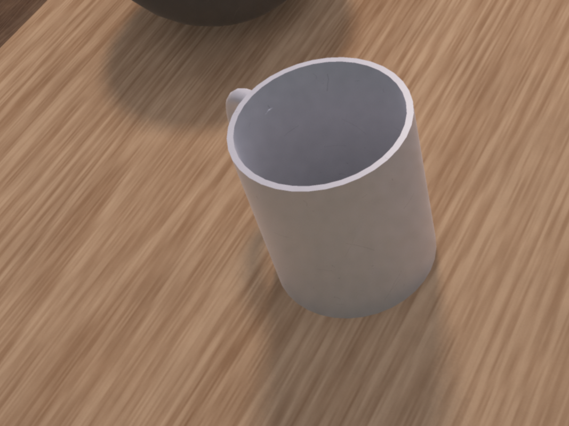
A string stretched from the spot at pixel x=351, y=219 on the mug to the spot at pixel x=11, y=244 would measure 23.7 centimetres.
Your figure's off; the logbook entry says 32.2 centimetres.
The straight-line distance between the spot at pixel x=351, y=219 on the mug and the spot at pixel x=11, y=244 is 32.2 centimetres.
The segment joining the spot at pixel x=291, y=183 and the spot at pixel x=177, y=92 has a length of 20.5 centimetres.
